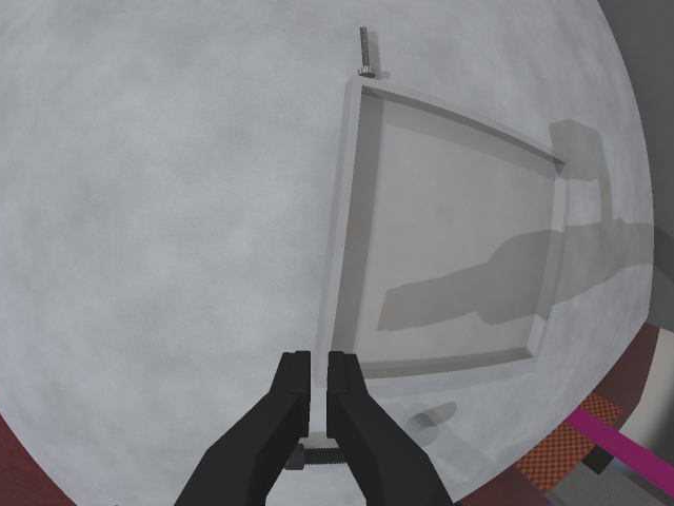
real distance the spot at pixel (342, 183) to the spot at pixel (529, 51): 21cm
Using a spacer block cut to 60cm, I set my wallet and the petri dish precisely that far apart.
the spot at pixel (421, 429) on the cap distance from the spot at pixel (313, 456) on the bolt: 7cm
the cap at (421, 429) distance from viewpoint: 17cm
